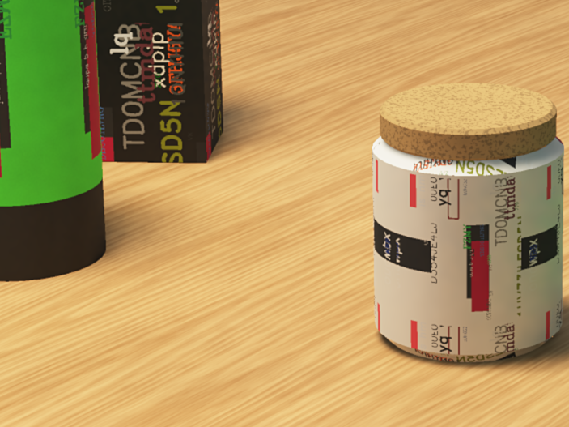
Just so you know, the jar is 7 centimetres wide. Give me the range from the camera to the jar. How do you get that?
Real size ~ 7.0 cm, as given
Endpoints: (373, 222), (562, 222)
Apparent size = 562 - 373 = 189 px
Focal length ~ 2370 px
Distance from the camera = focal length * real size / apparent size = 2370 * 7.0 / 189 = 87.8 cm
